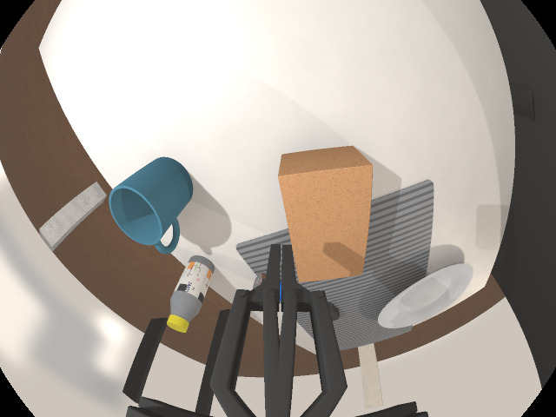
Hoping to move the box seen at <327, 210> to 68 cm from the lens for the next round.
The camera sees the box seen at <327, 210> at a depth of 17 cm.
